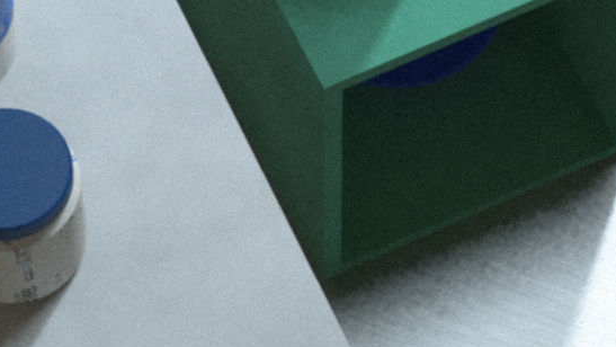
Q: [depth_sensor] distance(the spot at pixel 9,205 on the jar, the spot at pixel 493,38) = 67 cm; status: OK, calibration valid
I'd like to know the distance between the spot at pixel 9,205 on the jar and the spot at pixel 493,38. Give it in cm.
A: 67 cm
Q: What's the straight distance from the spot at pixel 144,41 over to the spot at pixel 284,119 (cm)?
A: 33 cm
